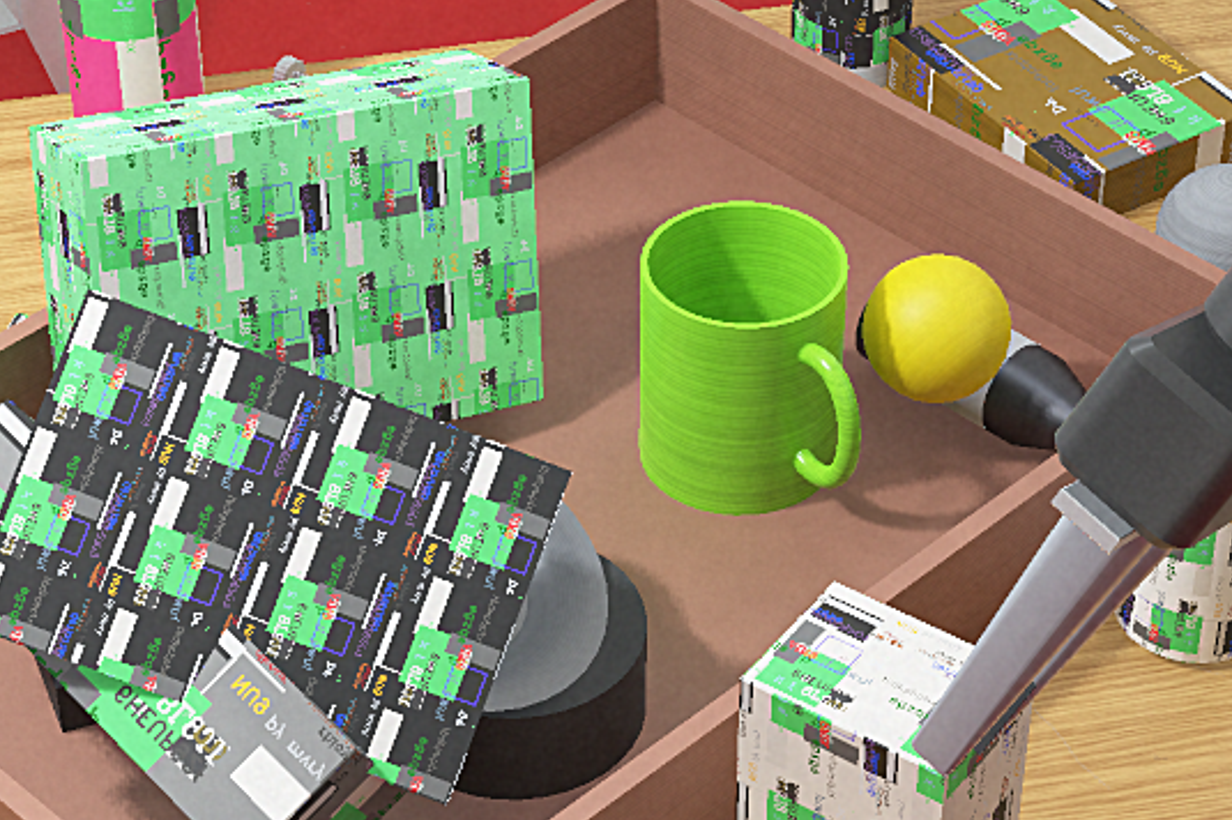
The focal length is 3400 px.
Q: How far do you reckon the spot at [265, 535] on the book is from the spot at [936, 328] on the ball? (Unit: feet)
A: 1.1 feet
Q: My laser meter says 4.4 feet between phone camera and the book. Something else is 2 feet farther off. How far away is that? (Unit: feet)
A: 6.4 feet
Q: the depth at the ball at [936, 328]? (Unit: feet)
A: 4.9 feet
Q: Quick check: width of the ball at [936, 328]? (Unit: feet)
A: 0.2 feet
